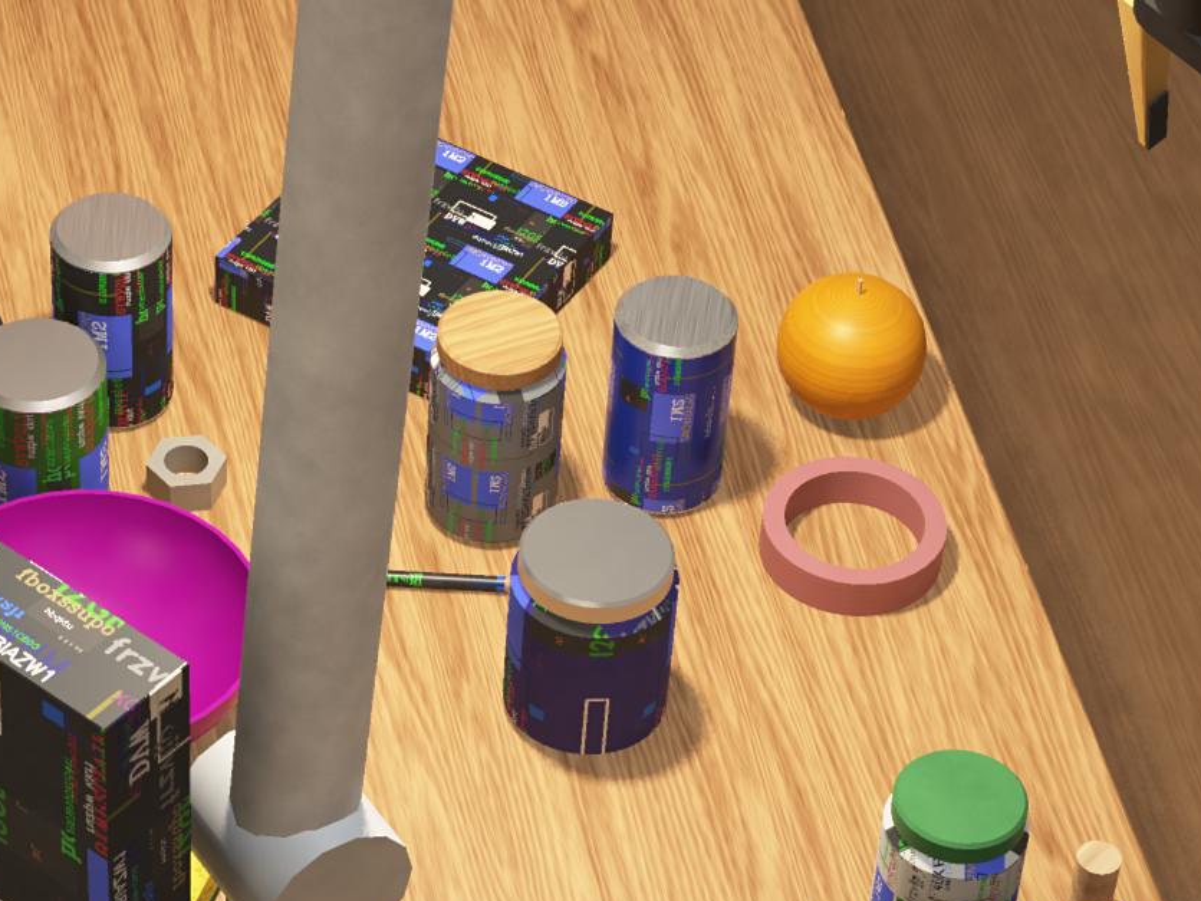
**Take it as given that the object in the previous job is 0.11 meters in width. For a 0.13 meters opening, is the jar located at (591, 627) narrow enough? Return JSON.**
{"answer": true}

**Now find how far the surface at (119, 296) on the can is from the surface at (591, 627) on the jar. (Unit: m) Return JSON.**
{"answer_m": 0.34}

